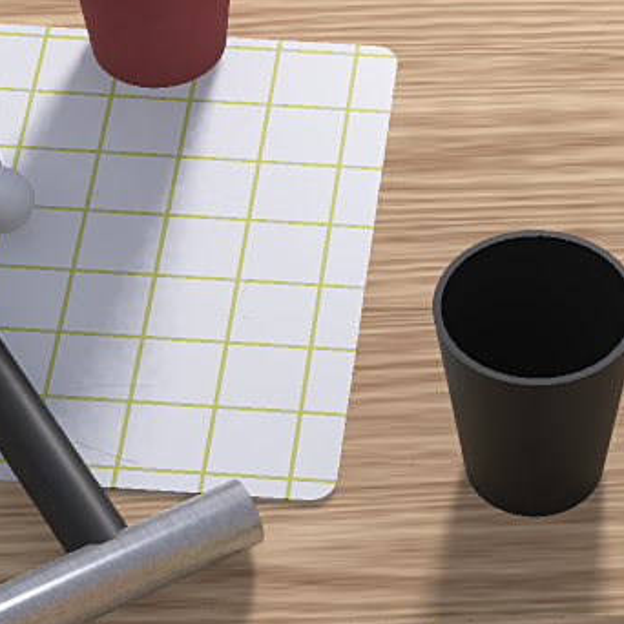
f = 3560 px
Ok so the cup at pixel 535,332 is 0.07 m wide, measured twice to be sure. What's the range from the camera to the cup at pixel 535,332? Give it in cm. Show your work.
Actual size = 7.0 cm, as given
Edges: (441, 350), (620, 393)
Size in the image = √((620 − 441)² + (393 − 350)²) = 184 px
Depth = focal length × actual size / size in the image = 3560 × 7.0 / 184 = 135.4 cm
